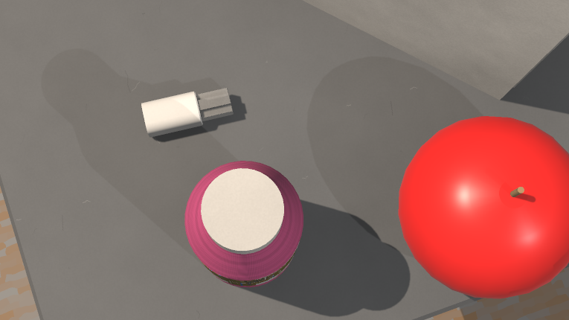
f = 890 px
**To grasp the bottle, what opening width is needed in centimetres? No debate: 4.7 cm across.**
4.7 cm

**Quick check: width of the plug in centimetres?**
1.6 cm

